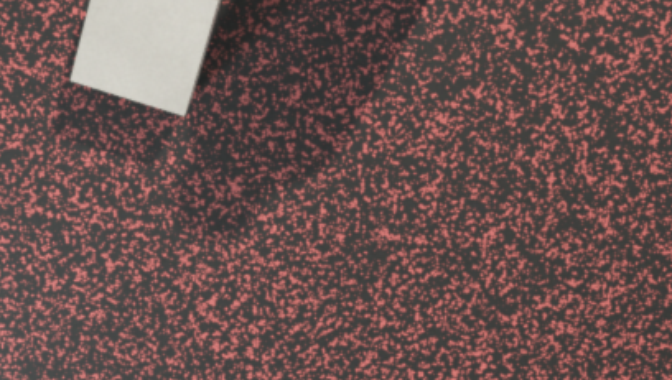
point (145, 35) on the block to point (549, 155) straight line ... 165 mm.
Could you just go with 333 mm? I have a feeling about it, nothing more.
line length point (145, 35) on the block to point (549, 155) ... 165 mm.
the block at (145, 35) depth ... 308 mm.
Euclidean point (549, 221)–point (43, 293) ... 209 mm.
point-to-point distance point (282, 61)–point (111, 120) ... 70 mm.
